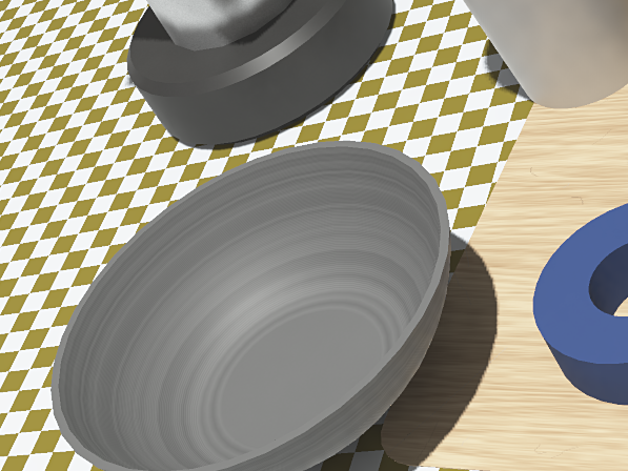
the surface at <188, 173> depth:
693 millimeters
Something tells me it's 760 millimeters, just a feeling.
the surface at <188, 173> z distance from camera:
693 millimeters
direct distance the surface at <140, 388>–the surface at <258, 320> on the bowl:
50 millimeters
